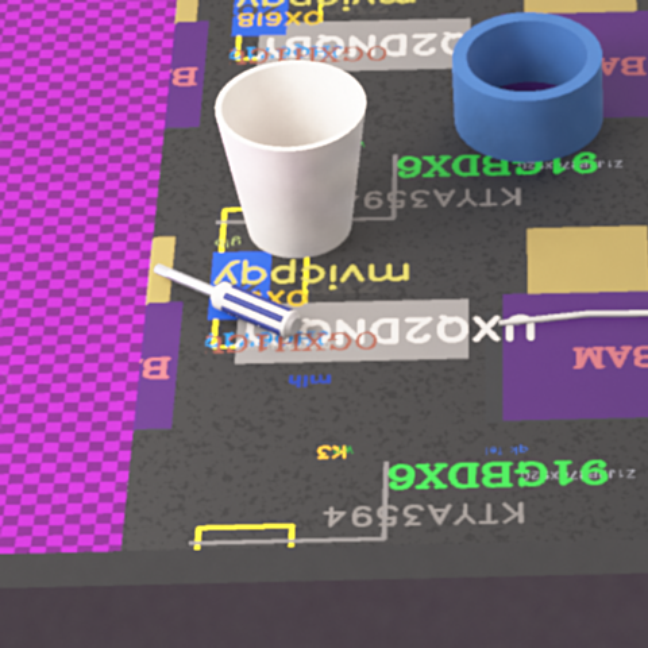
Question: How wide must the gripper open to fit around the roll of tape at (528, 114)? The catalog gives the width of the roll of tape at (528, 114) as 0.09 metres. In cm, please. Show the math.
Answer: Real size = 9.0 cm (your figure)
Answer: 9.0 cm
